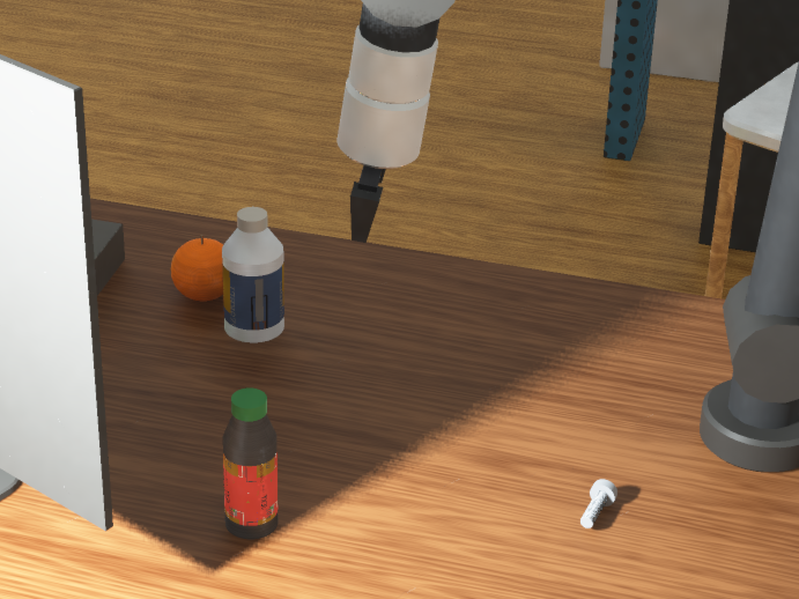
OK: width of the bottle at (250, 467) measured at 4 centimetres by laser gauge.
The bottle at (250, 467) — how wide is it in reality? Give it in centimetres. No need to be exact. 4
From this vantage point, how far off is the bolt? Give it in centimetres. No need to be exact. 142
